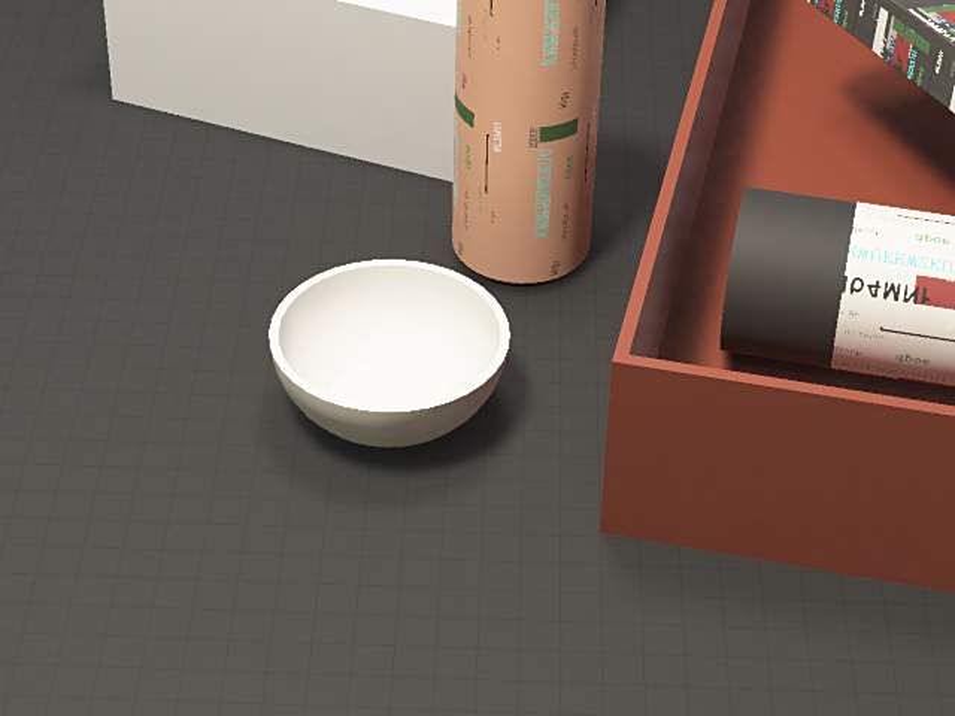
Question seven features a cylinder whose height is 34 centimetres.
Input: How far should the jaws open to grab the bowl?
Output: Something like 8 centimetres.
